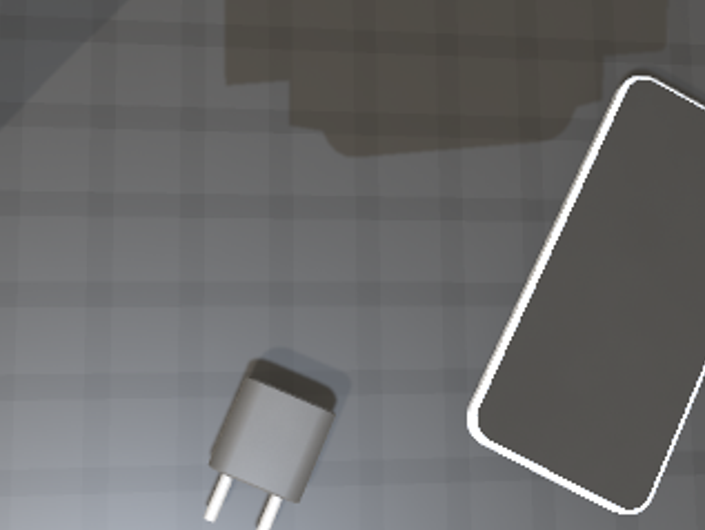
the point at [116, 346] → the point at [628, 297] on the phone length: 7.6 inches
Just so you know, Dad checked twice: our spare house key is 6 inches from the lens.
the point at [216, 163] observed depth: 14.7 inches
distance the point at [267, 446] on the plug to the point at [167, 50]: 6 inches
